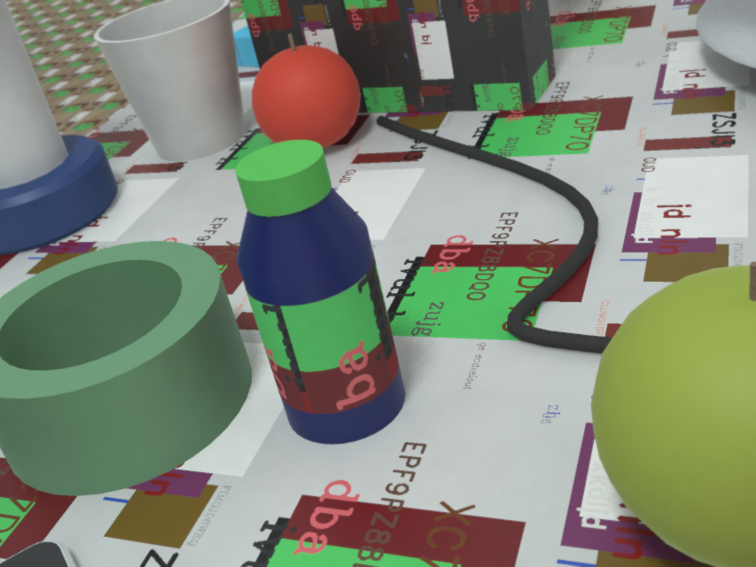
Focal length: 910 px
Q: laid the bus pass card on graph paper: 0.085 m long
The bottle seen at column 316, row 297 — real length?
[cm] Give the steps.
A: Depth ≈ 32.1 cm
Edge pixels: (277, 142), (350, 441)
Size in pixels = √((350 − 277)² + (441 − 142)²) = 308 px
Actual size = depth × size in pixels ÷ focal length = 32.1 × 308 ÷ 910 = 10.9 cm
